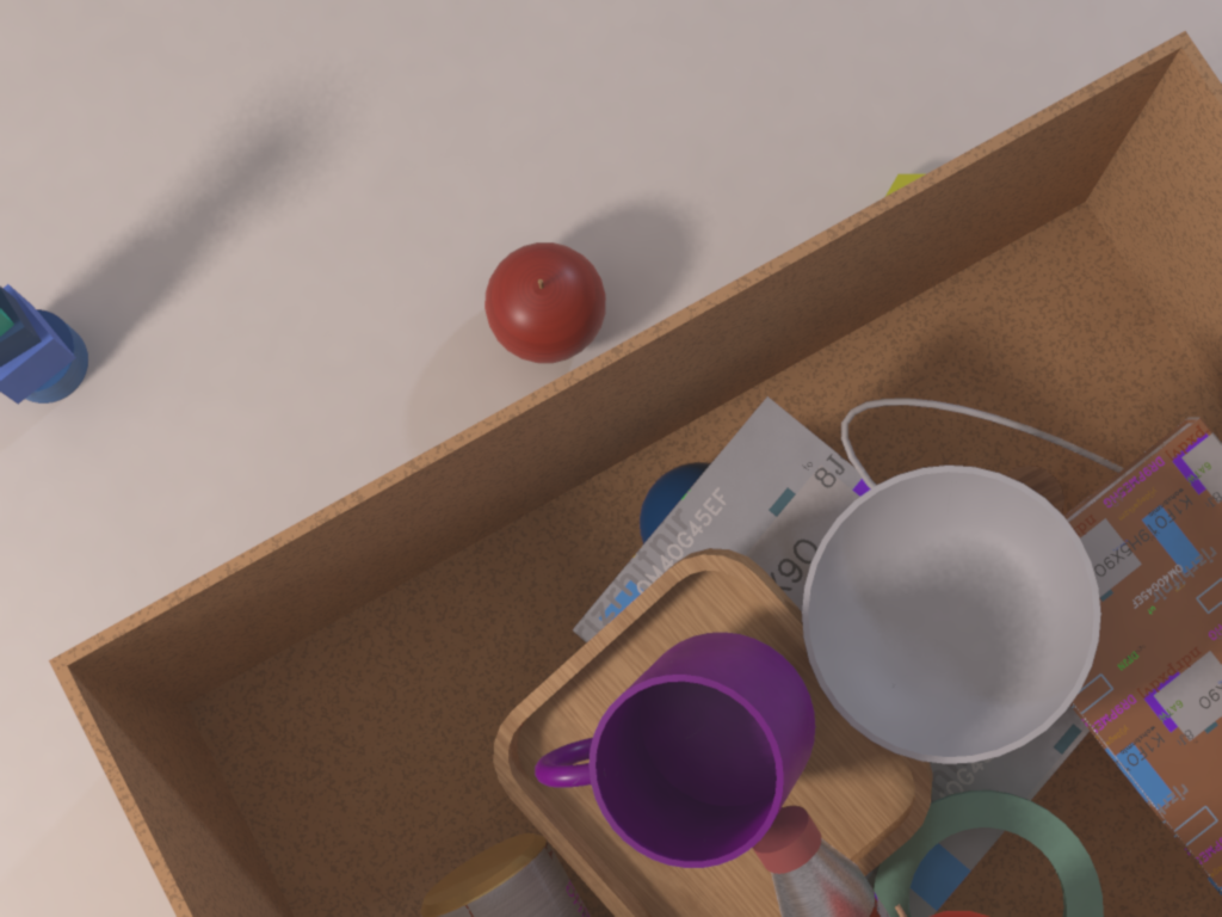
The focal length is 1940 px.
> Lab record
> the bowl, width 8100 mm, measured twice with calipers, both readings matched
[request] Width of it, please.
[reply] That 8100 mm doesn't fit this picture. I'd estimate 137 mm.
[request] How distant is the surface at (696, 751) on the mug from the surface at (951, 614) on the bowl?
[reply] Somewhere around 139 mm.
